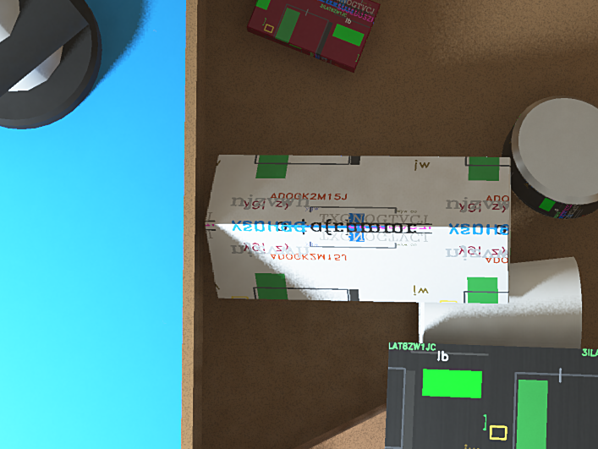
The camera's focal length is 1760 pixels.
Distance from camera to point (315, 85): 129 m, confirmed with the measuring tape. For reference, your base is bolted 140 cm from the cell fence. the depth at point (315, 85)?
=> 129 m can't be right. It looks like about 129 cm.
